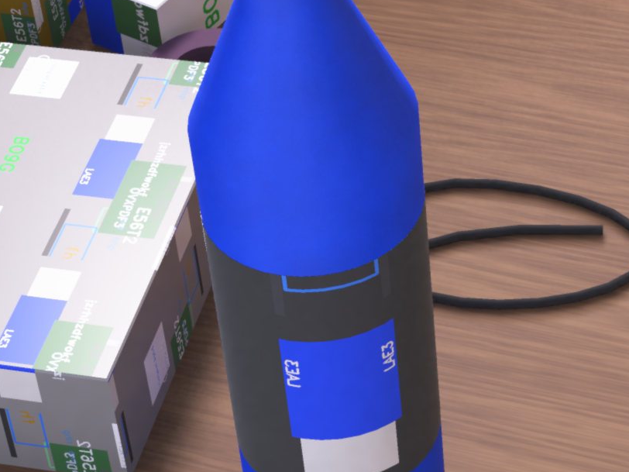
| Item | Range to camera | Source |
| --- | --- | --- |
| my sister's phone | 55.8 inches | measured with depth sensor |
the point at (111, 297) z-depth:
34.6 inches
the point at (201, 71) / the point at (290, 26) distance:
11 inches
